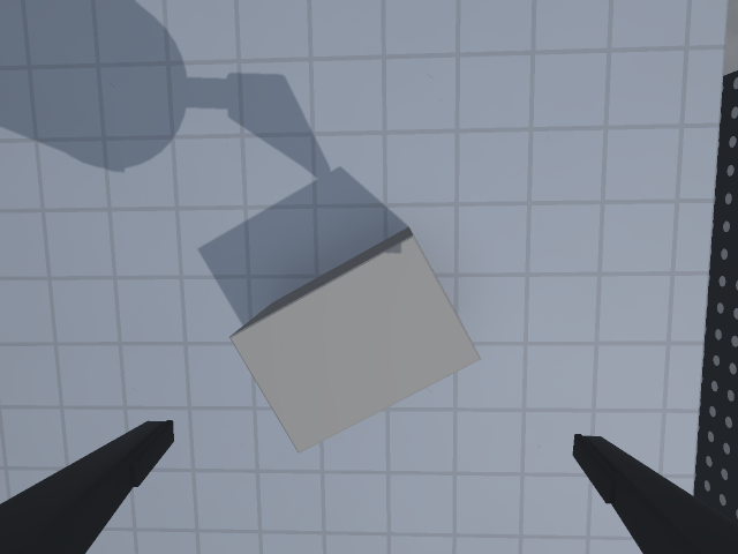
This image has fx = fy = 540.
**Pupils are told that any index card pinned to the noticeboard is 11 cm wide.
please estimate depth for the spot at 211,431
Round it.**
approximately 36 cm

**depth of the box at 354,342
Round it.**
approximately 25 cm

